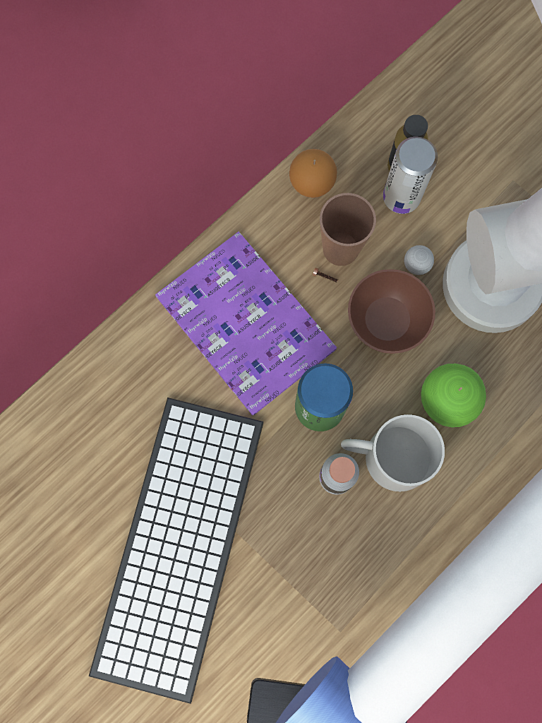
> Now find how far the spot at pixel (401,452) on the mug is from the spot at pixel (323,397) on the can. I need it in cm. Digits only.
16.8
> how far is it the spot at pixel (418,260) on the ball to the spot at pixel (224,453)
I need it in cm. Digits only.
36.1
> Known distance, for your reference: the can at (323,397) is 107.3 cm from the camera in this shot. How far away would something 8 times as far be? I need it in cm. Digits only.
858.4
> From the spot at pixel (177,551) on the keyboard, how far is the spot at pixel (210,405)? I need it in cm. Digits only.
19.3
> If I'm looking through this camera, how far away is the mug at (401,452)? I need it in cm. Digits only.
117.7
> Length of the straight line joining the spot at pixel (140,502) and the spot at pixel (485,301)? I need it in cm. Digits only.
51.7
